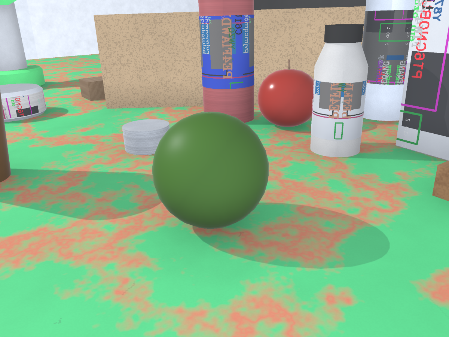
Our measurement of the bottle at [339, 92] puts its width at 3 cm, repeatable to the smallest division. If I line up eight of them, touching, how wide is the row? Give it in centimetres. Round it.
24

